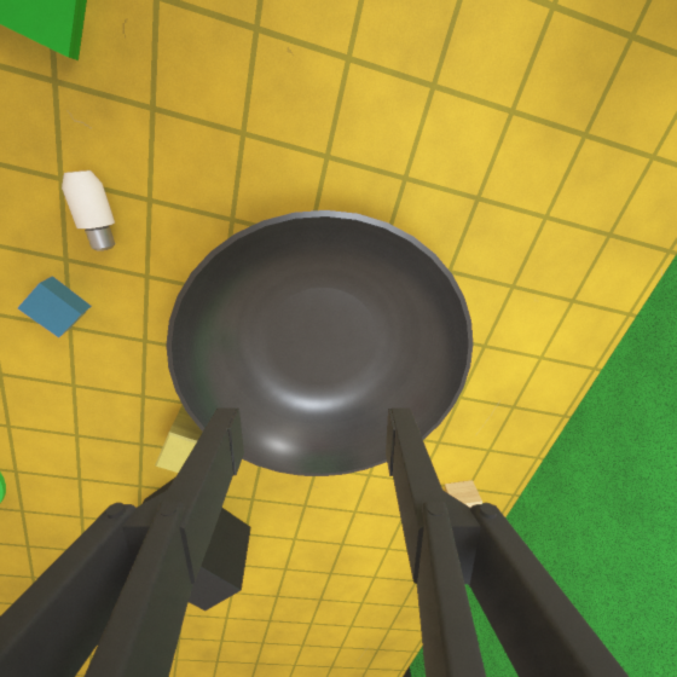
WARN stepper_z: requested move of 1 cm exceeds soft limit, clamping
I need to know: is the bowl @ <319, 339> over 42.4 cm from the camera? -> No
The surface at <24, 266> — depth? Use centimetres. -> 24.2 cm
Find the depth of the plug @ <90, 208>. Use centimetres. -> 21.2 cm
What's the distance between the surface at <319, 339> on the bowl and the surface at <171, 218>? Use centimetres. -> 12.1 cm
